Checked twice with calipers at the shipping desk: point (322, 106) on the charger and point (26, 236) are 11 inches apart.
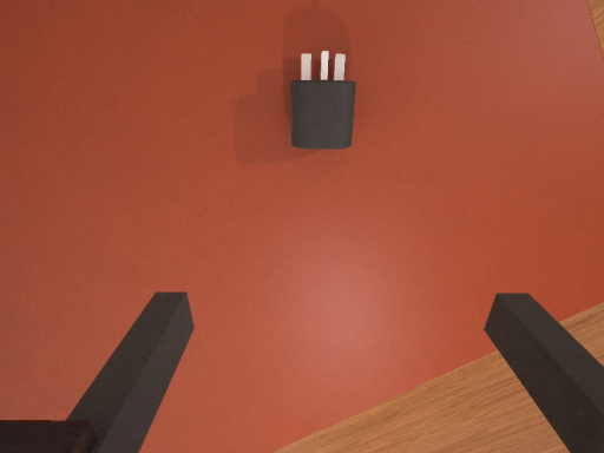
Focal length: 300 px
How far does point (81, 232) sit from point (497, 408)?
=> 76.6 inches
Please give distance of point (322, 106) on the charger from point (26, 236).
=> 11 inches
